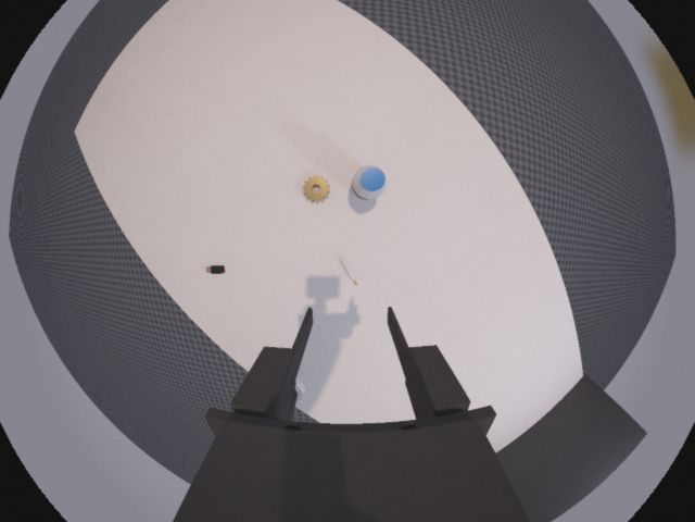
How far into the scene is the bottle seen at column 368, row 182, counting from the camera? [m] That's 0.275 m.
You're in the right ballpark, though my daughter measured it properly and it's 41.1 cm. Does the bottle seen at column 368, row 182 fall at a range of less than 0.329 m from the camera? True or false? false
